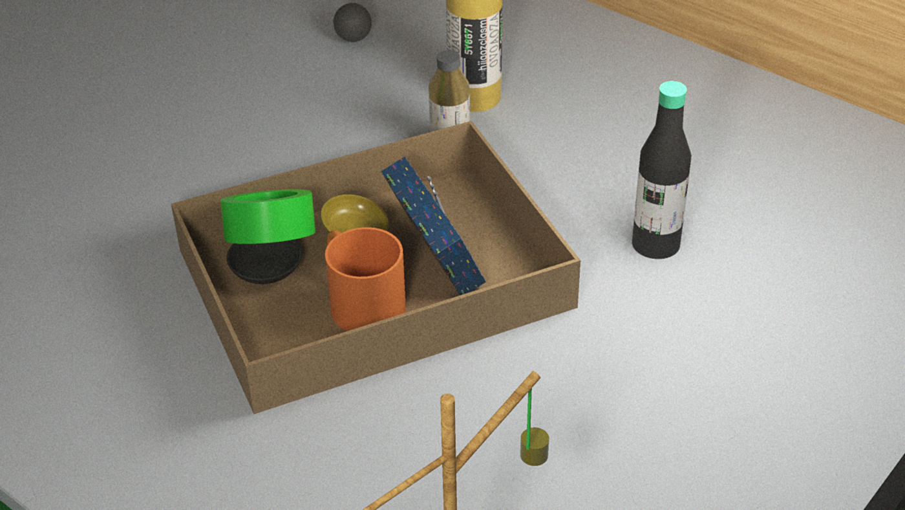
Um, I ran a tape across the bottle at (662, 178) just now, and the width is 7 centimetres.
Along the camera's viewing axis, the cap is 147 centimetres out.
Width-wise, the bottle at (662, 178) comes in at 7 centimetres.
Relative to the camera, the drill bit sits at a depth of 203 centimetres.
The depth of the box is 190 centimetres.
